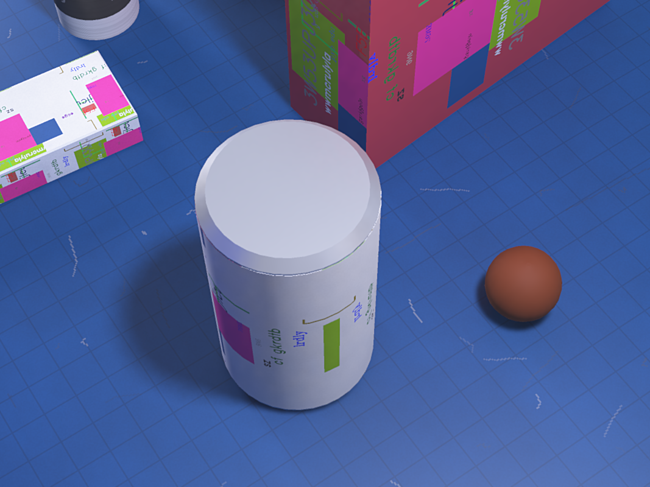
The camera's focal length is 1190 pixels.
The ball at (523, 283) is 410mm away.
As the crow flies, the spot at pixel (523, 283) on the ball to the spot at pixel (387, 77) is 87mm.
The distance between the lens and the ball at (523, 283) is 410mm.
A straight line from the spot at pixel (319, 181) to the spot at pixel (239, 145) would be 27mm long.
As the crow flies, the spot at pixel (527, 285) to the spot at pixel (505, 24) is 110mm.
